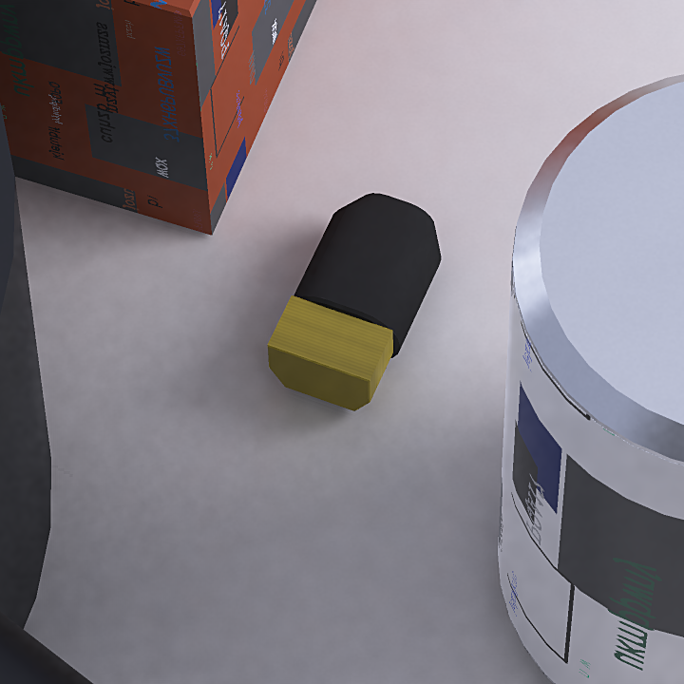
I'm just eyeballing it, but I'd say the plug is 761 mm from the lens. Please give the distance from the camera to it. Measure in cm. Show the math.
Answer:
Actual size ≈ 2.2 cm
Endpoints: (304, 273), (410, 325)
Apparent size = √((410 − 304)² + (325 − 273)²) = 118 px
Focal length ≈ 3480 px
Distance = focal length × actual size ÷ apparent size = 3480 × 2.2 ÷ 118 = 64.9 cm
